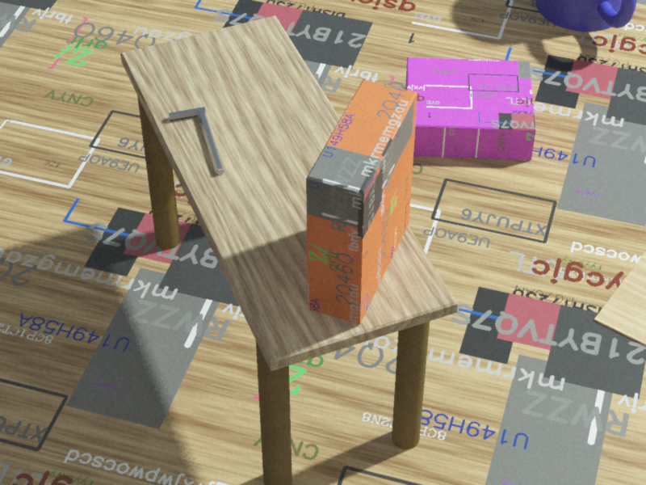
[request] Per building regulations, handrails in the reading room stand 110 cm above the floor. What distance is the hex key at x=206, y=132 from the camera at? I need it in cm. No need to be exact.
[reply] Estimated at 69 cm.
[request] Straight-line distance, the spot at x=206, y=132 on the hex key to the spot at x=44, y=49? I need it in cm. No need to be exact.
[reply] I get 31 cm.
